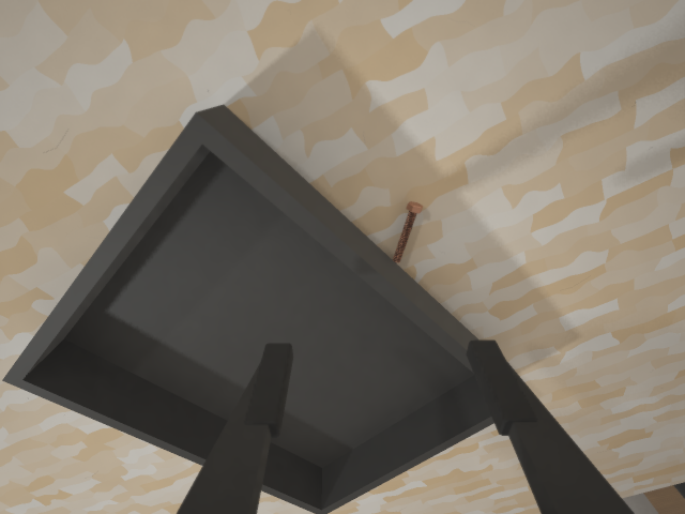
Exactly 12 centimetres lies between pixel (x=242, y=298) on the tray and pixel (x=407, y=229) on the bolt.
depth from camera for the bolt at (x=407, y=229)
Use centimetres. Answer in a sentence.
In camera coordinates, the bolt at (x=407, y=229) has a depth of 20 centimetres.
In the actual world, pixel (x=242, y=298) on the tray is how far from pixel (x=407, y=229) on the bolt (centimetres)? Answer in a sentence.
As the crow flies, pixel (x=242, y=298) on the tray to pixel (x=407, y=229) on the bolt is 12 centimetres.
